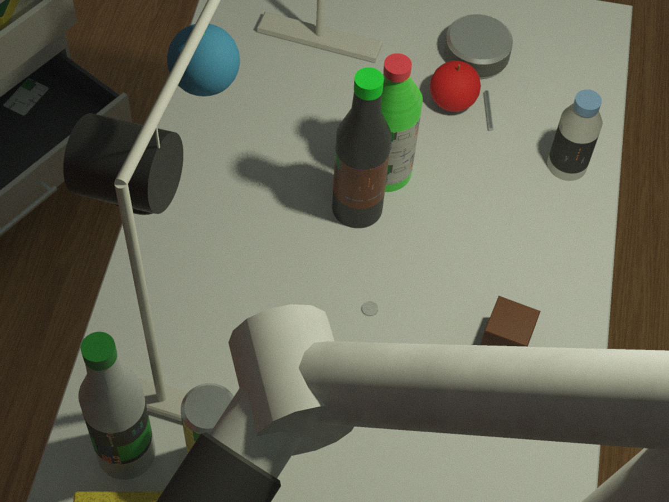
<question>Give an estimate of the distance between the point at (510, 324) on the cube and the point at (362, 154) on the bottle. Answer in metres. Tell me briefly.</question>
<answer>That's roughly 0.241 metres.</answer>
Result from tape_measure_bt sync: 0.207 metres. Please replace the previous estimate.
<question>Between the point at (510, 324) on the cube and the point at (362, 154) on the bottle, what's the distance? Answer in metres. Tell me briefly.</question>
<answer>According to the information above, 0.207 metres.</answer>
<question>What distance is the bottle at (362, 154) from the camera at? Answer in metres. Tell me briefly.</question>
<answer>The depth is 1.115 metres.</answer>
